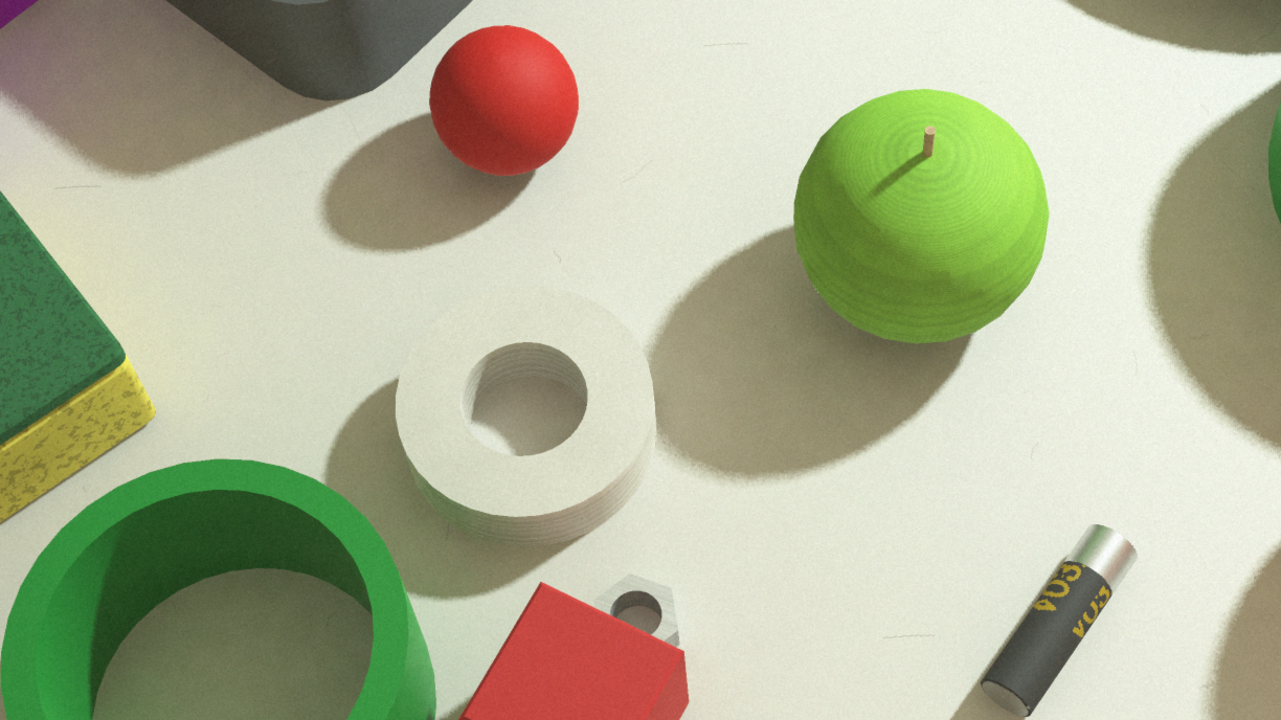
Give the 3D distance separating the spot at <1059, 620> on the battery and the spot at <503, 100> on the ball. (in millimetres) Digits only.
195
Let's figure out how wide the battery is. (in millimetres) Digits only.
14
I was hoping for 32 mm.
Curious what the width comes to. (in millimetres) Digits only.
14
